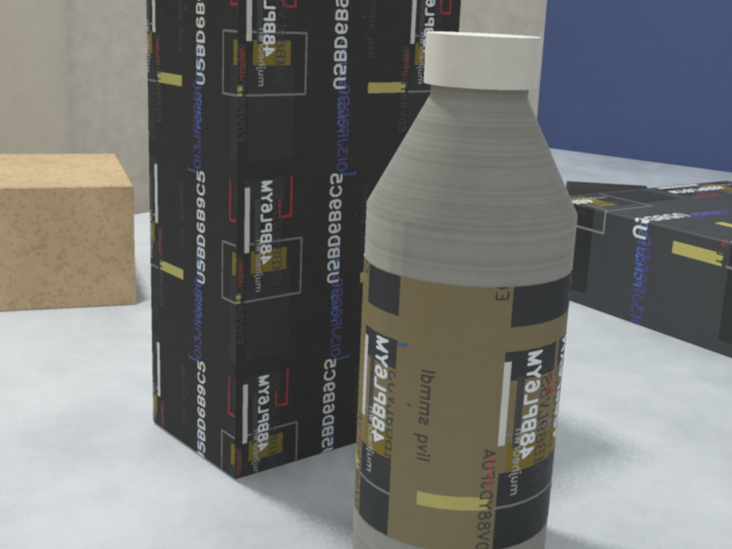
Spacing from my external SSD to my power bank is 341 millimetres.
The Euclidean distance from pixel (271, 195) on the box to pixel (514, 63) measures 101 millimetres.
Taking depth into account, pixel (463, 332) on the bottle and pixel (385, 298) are 23 millimetres apart.
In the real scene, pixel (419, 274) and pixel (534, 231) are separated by 31 millimetres, point to point.
